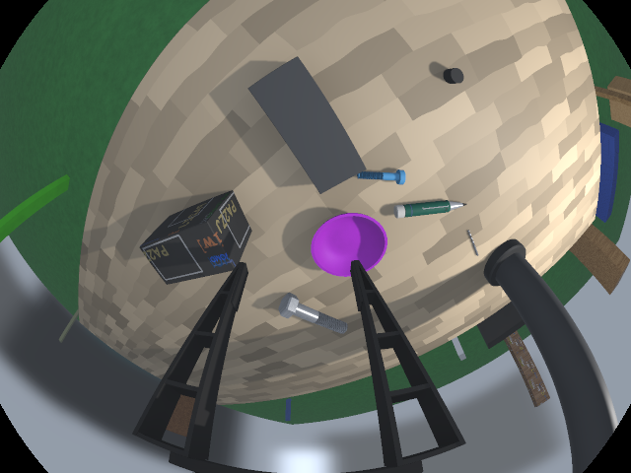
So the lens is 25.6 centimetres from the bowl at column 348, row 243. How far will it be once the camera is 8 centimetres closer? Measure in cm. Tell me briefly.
That would be 17.6 centimetres.
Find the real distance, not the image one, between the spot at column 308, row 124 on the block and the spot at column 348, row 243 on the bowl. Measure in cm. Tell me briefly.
I get 14.3 centimetres.
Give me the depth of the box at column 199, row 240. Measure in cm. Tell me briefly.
The depth is 17.3 centimetres.
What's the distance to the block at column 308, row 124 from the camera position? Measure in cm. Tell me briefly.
That's 16.2 centimetres.
